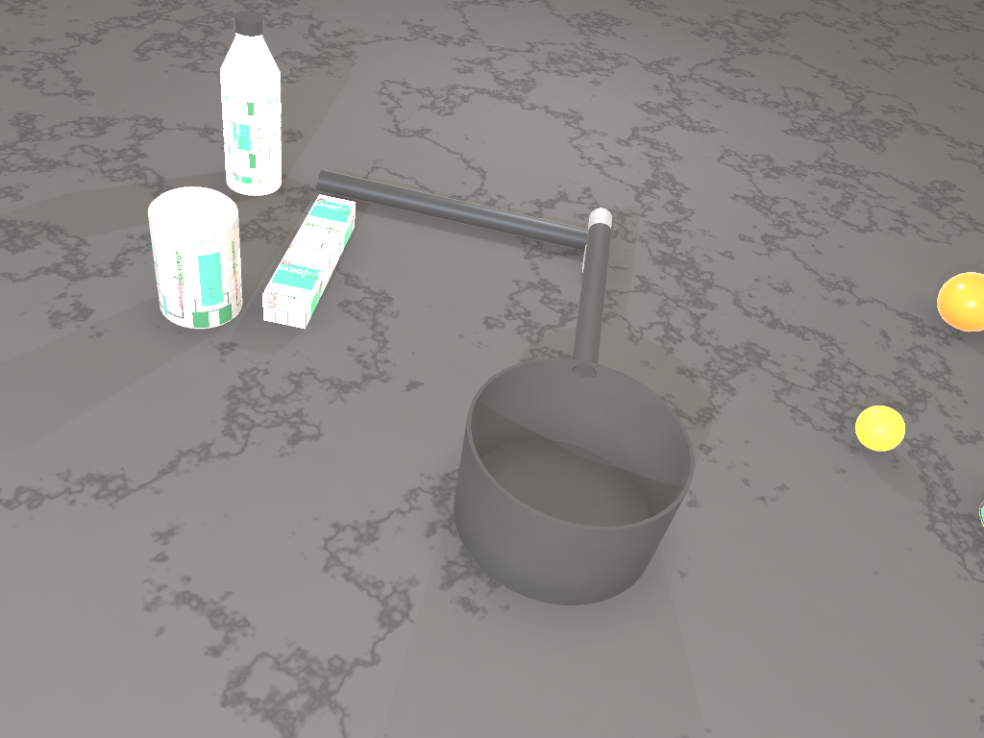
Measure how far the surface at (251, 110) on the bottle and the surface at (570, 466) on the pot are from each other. 50.1 centimeters
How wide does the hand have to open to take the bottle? 5.9 centimeters
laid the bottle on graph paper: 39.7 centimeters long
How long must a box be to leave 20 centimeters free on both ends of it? 79.7 centimeters
